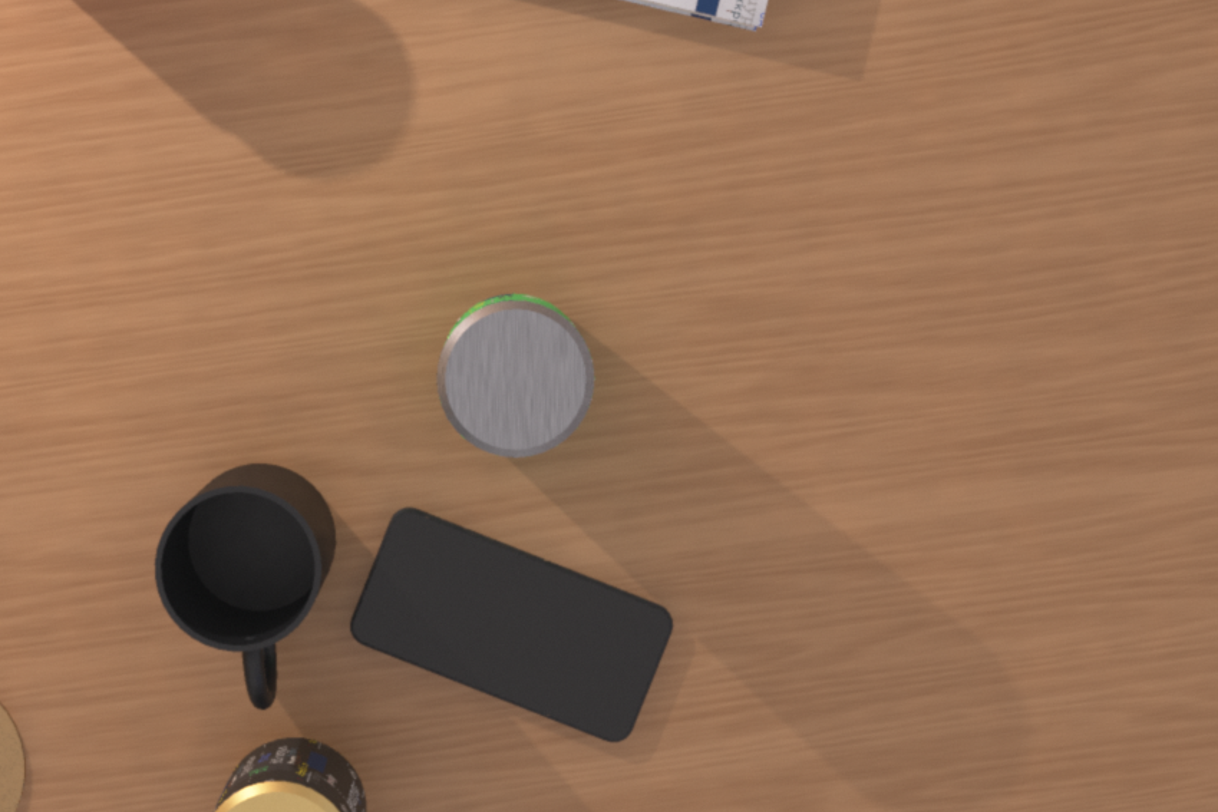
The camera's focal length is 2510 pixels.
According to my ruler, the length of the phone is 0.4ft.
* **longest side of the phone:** 0.4ft
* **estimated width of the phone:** 0.2ft
